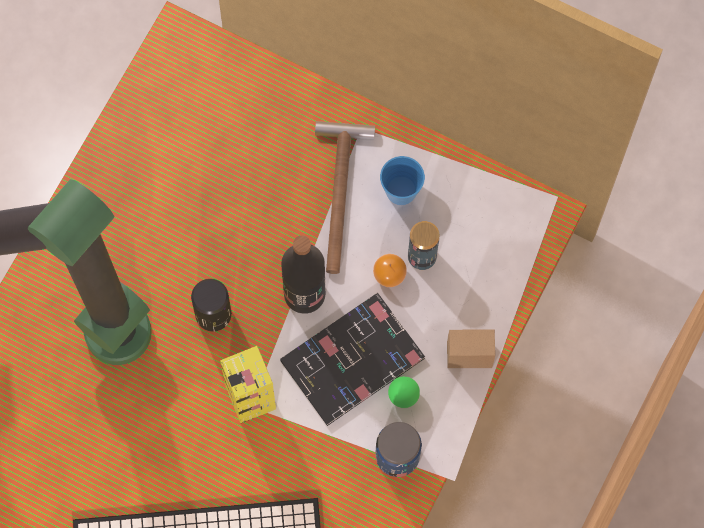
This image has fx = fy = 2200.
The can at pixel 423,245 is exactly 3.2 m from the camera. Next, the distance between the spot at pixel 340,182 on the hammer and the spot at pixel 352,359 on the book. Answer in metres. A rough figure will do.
0.3
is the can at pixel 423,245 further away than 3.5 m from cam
No
